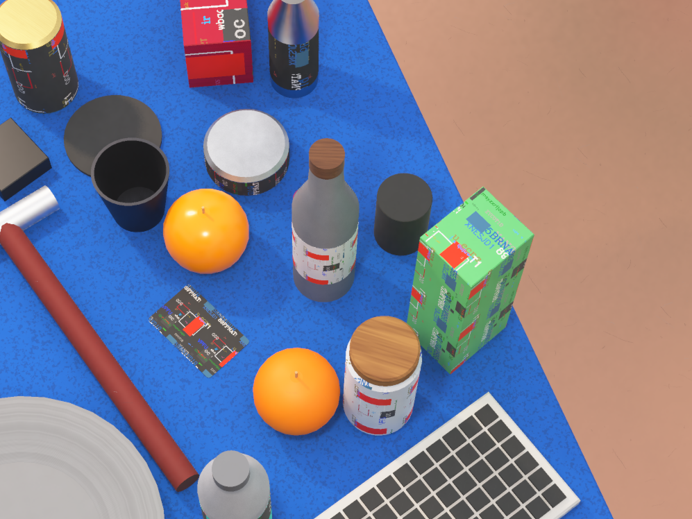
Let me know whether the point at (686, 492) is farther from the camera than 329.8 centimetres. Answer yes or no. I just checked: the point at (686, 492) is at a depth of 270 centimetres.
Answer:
No
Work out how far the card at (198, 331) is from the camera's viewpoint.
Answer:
175.6 centimetres
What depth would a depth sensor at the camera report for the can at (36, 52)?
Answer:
176.1 centimetres
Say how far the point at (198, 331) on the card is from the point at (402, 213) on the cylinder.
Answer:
28.9 centimetres
